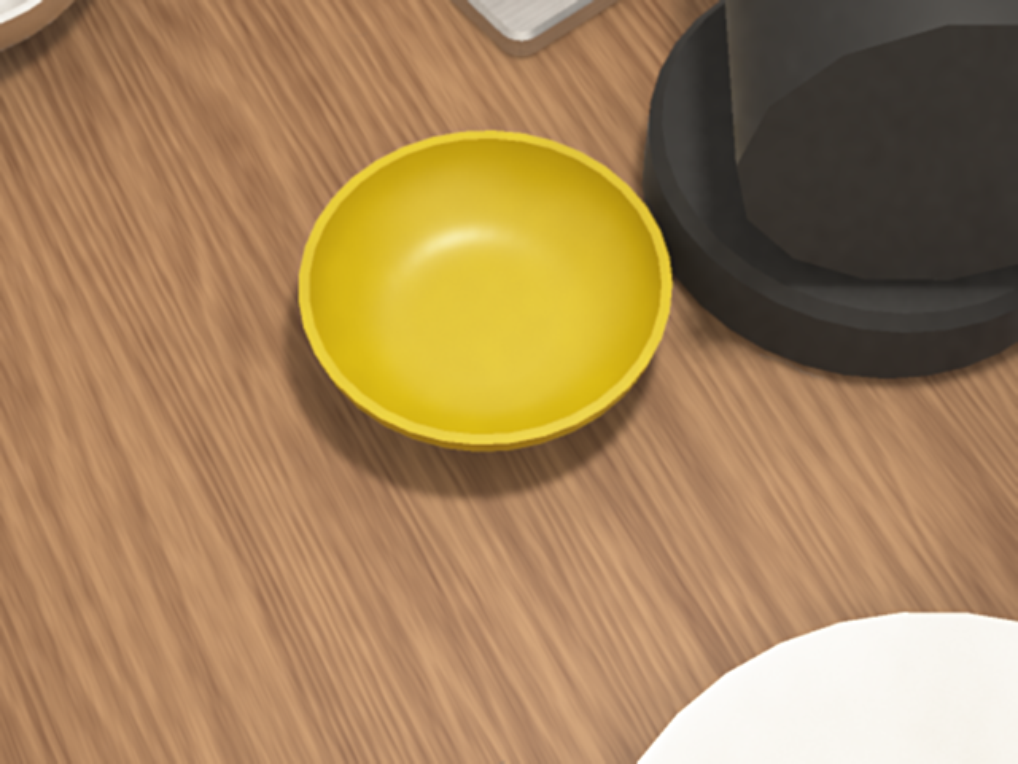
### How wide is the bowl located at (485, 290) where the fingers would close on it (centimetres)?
10.9 centimetres or so.

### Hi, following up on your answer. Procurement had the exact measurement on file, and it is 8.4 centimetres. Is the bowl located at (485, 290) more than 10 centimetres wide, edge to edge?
No

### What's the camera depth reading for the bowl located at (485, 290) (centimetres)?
39.5 centimetres from the camera.

